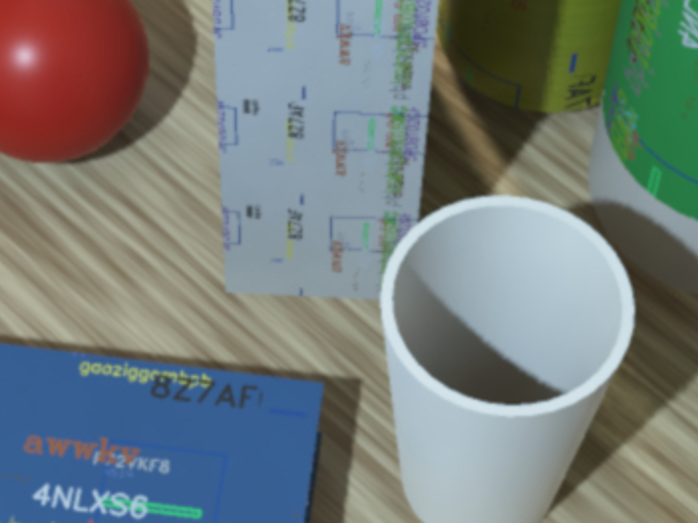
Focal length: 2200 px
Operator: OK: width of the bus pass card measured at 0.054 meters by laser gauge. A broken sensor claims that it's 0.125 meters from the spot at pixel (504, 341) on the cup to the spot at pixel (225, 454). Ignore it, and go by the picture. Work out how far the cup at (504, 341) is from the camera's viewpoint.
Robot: 0.639 meters
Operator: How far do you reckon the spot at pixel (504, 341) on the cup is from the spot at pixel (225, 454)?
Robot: 0.087 meters
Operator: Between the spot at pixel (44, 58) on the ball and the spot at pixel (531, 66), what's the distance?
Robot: 0.156 meters
